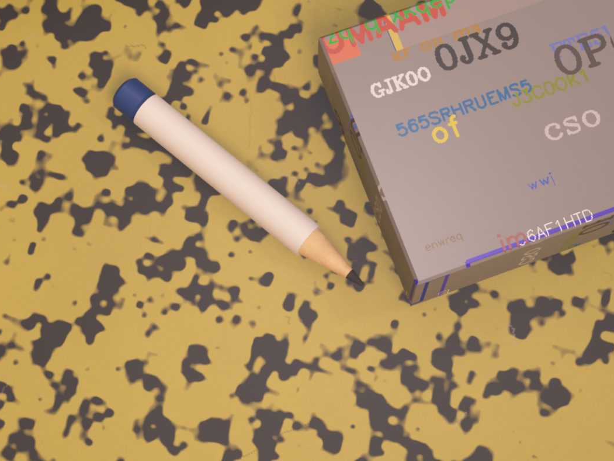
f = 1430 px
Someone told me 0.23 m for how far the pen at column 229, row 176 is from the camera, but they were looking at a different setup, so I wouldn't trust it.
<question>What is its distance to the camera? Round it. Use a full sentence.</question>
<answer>The range from the camera to the pen at column 229, row 176 is 0.39 m.</answer>
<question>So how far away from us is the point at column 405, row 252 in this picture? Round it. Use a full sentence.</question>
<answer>Relative to the camera, the point at column 405, row 252 sits at a depth of 0.37 m.</answer>
